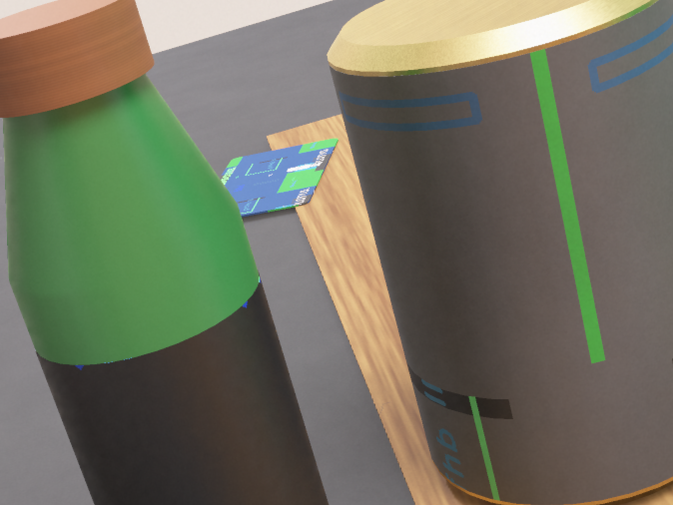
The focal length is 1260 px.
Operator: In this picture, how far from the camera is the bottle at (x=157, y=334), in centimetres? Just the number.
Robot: 21.4
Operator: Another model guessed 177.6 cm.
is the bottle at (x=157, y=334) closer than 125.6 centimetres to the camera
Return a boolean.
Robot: true
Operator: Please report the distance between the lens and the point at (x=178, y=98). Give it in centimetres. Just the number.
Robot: 77.9
